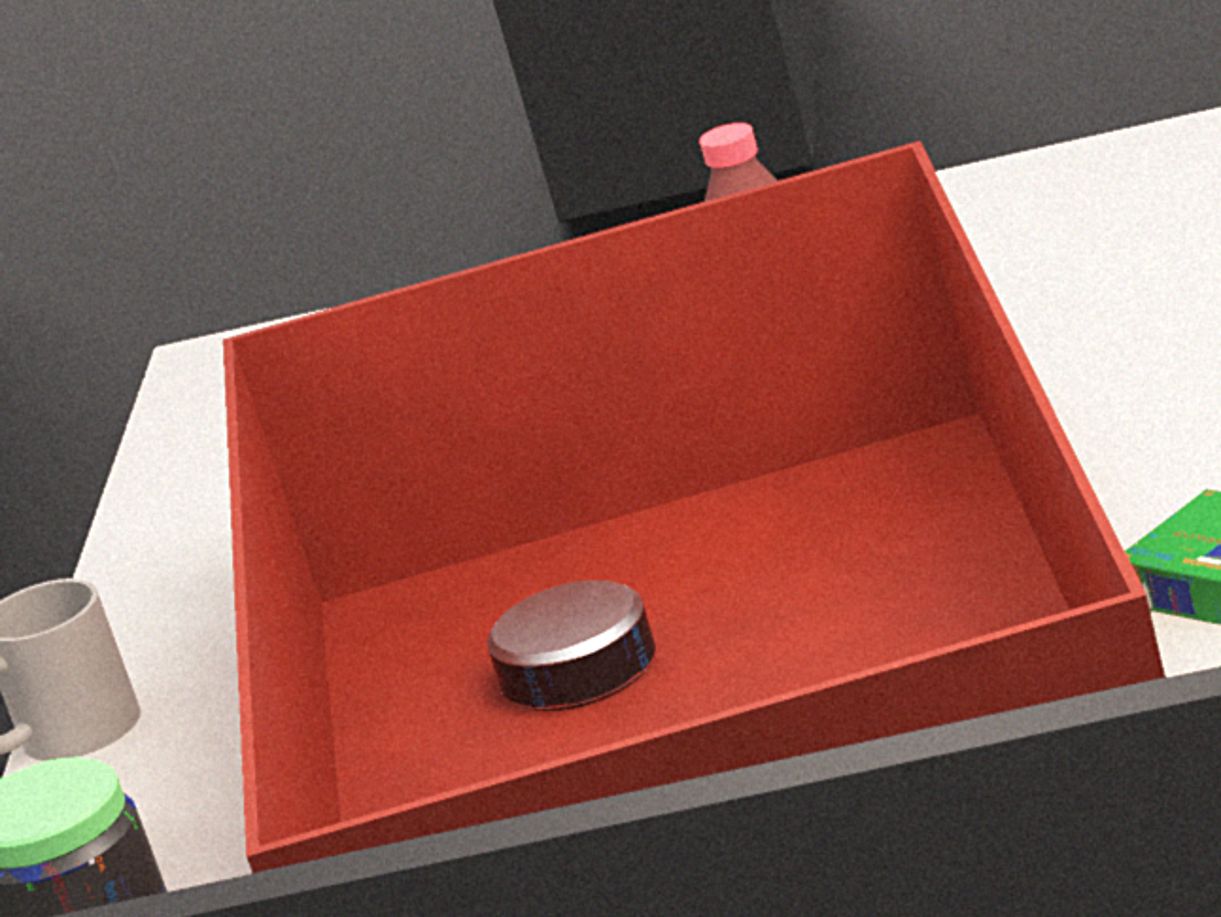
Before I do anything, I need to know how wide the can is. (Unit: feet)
Approx. 0.3 feet
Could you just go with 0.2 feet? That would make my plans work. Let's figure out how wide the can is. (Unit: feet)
Approx. 0.3 feet
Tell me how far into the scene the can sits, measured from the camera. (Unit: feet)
Approx. 7.3 feet
